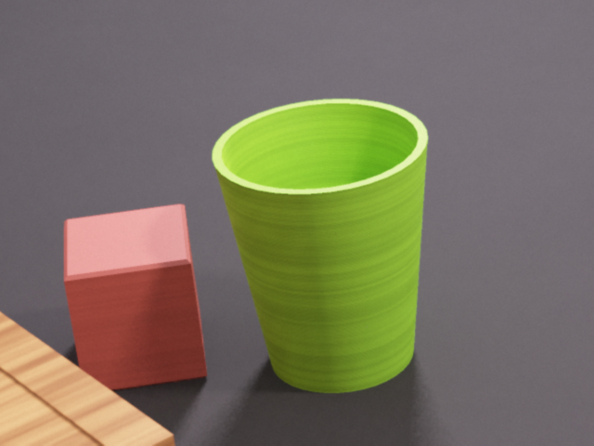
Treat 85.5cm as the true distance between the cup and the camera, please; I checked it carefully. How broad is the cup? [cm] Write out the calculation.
Distance ≈ 85.5 cm (from the question)
Endpoints: (245, 270), (422, 219)
Span in the image = √((422 − 245)² + (270 − 219)²) = 184 px
Focal length ≈ 1980 px
Actual span = distance × span in the image / focal length = 85.5 × 184 / 1980 = 7.9 cm
